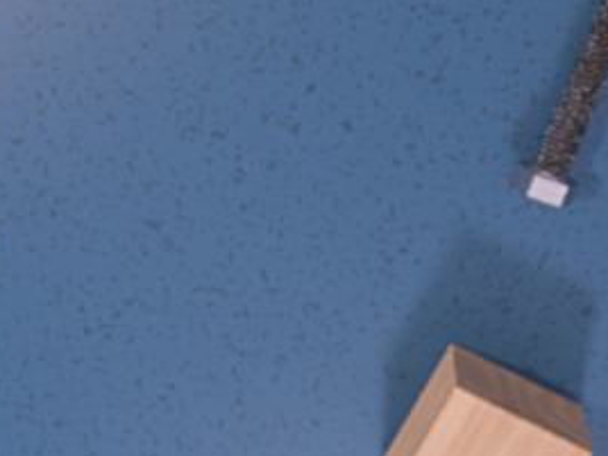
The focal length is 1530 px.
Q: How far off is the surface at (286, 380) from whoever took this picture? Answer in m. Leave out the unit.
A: 0.43
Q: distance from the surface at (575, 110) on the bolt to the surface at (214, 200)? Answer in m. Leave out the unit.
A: 0.1
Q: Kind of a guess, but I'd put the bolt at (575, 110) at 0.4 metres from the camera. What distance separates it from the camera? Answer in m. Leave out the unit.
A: 0.39
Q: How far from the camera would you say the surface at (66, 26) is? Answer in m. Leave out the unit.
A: 0.4
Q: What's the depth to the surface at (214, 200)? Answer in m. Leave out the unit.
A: 0.42
